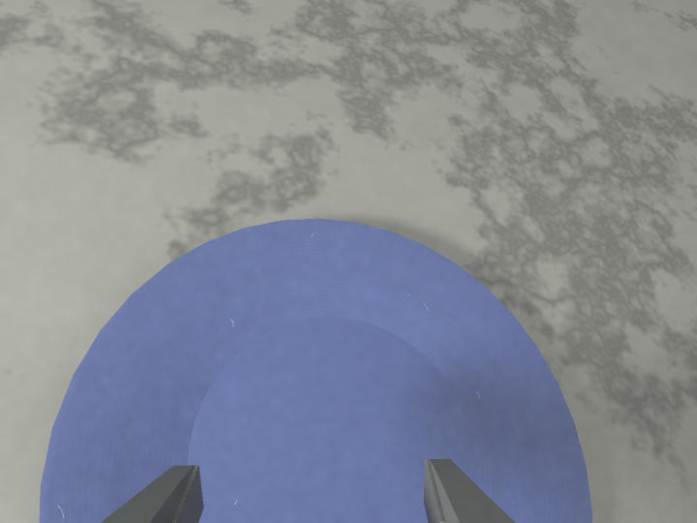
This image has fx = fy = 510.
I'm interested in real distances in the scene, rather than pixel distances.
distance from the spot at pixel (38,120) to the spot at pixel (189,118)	8 cm
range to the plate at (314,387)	25 cm
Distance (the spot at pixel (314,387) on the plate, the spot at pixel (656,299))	25 cm
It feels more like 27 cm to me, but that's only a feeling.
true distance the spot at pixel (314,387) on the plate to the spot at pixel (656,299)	25 cm
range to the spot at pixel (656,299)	35 cm
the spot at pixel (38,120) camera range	28 cm
